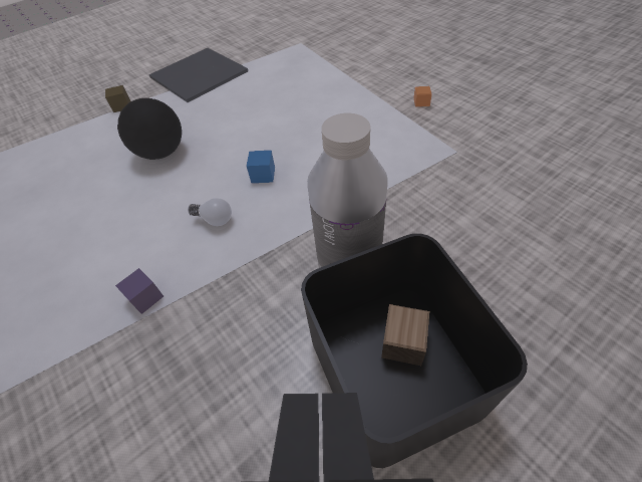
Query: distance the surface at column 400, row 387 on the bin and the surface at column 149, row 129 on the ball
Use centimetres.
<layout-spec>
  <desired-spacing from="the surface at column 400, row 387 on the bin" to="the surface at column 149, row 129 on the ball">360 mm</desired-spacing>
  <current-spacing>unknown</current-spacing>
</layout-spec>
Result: 35
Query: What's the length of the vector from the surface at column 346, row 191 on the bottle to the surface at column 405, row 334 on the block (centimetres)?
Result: 10.7
